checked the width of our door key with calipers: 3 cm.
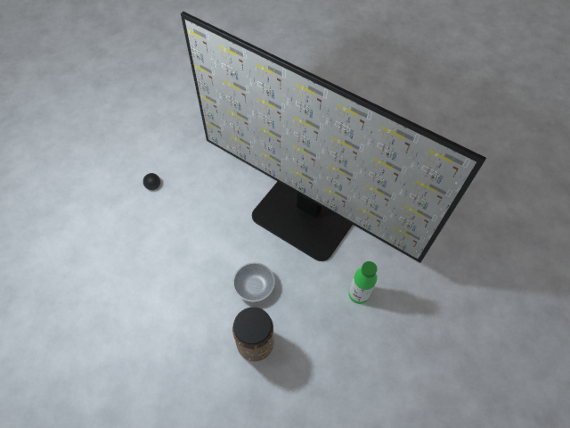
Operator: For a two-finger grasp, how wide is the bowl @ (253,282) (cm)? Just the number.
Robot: 9
